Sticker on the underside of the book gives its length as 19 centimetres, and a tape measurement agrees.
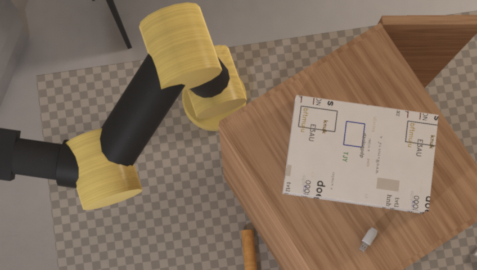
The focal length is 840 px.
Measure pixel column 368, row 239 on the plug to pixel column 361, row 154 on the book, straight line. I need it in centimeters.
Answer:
11.1 centimetres
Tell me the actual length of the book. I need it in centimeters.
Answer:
19 centimetres
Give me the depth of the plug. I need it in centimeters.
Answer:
110.1 centimetres
